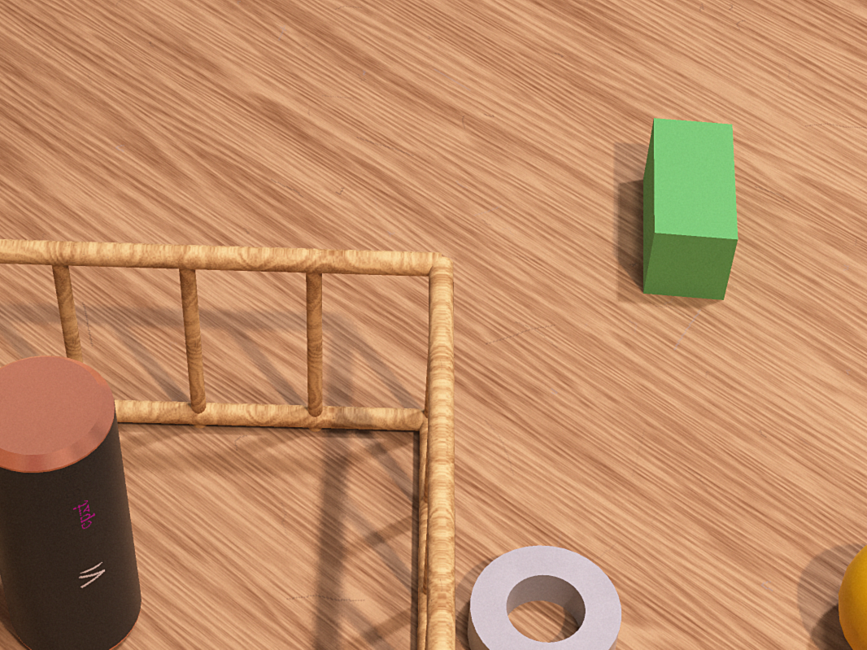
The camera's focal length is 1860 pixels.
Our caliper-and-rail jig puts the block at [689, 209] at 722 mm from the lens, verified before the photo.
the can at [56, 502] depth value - 551 mm
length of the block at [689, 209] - 73 mm
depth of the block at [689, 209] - 722 mm
